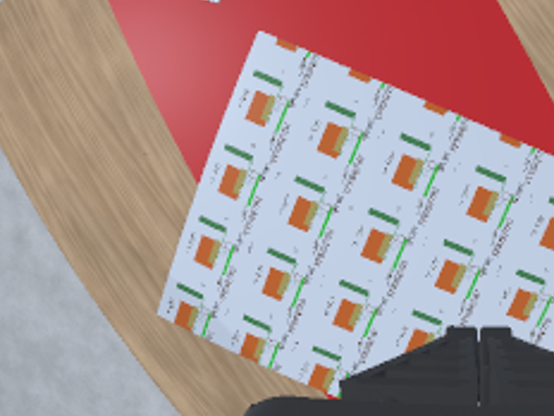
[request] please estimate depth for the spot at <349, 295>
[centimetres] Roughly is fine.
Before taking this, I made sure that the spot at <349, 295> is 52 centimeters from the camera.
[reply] 52
